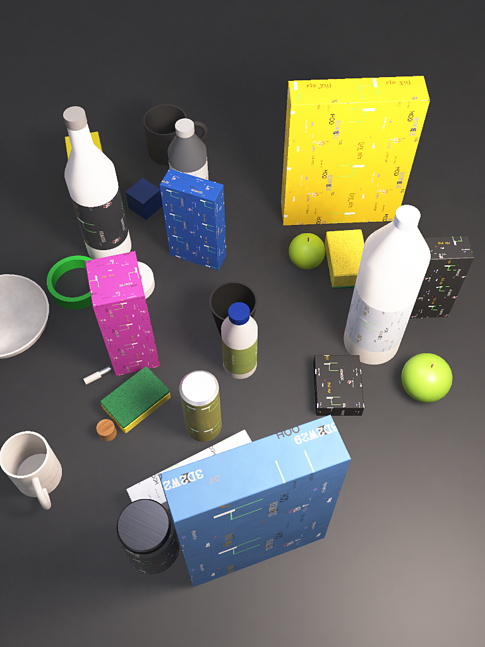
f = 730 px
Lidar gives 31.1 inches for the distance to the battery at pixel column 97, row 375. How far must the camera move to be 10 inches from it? 21.1 inches.
